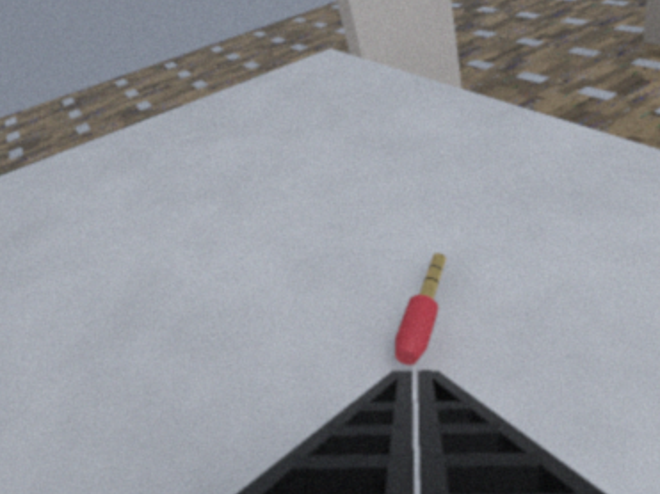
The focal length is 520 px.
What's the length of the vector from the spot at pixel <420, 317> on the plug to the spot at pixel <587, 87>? 226.6 centimeters.
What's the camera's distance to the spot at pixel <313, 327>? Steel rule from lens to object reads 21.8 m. It looks closer to 21.8 centimeters, so I'd double-check that 21.8 m.
